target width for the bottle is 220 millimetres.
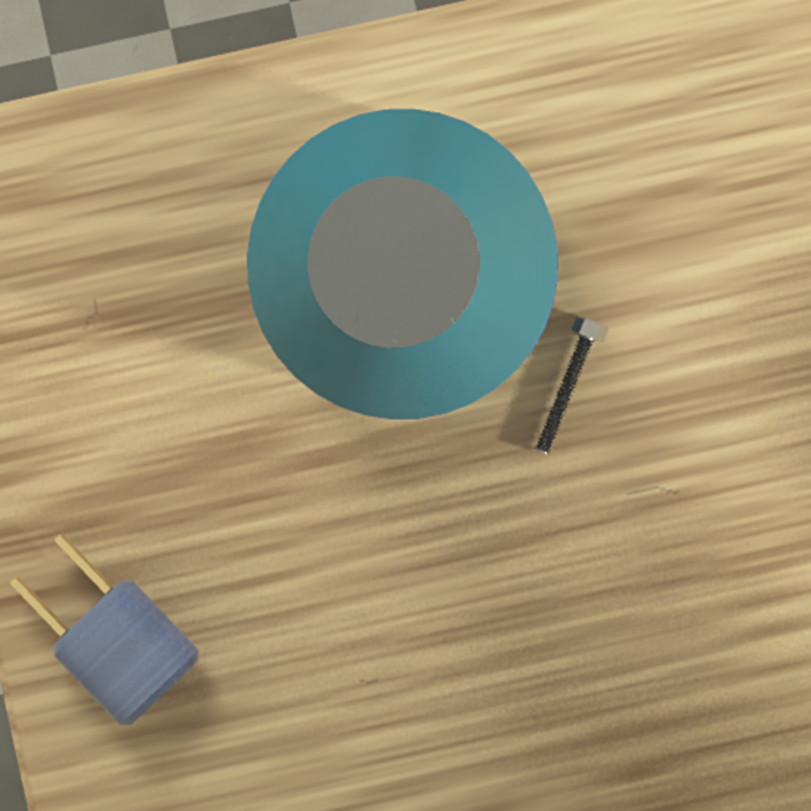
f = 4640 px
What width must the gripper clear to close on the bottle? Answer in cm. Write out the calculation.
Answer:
Distance from the camera ≈ 85.6 cm
Edges: (247, 263), (557, 263)
Size in the image = 557 - 247 = 310 px
True size = distance from the camera · size in the image / focal length = 85.6 · 310 / 4640 = 5.7 cm
